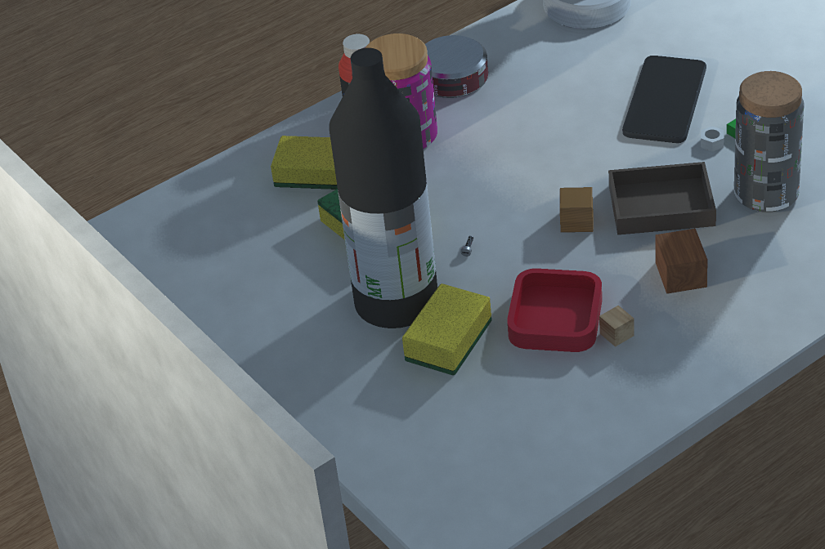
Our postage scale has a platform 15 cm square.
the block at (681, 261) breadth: 5 cm
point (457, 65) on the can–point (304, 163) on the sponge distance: 23 cm
